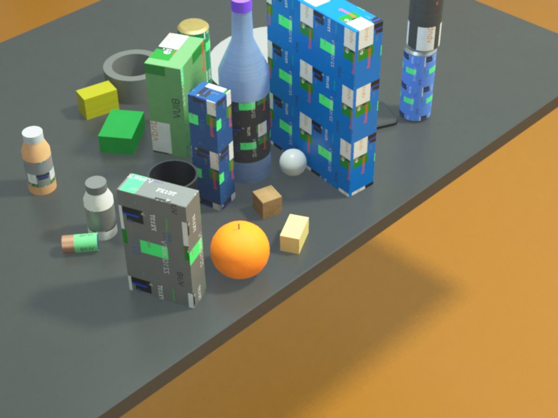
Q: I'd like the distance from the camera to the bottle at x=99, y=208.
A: 1.48 m
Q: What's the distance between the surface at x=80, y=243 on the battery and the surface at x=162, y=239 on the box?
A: 0.19 m
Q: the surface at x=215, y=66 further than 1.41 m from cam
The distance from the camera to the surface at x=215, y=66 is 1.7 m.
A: Yes
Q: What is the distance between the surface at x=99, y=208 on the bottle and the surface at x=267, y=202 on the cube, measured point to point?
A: 0.22 m
